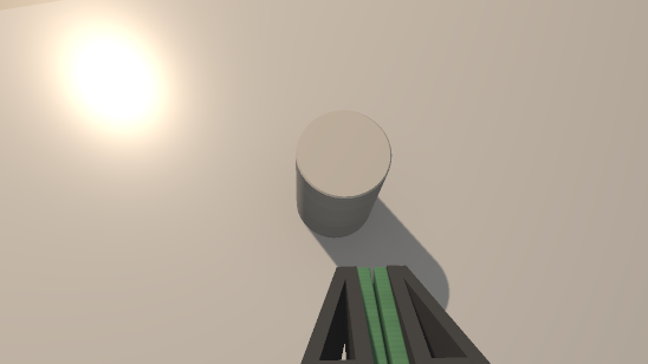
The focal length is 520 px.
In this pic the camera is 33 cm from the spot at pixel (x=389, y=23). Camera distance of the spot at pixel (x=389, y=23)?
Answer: 33 cm.
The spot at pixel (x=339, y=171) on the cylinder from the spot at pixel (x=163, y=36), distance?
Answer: Around 16.9 cm.
